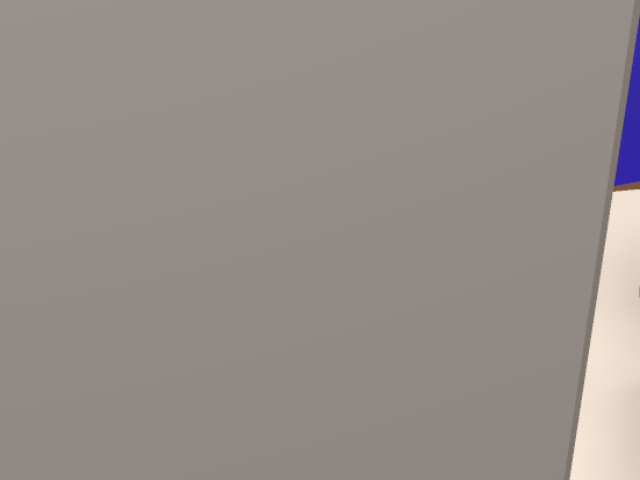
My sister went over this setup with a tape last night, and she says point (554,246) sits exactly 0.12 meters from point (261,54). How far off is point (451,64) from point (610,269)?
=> Straight line: 0.458 meters.
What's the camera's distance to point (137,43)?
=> The depth is 0.447 meters.
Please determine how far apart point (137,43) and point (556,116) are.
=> I get 0.122 meters.
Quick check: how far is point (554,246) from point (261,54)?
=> It comes to 0.12 meters.
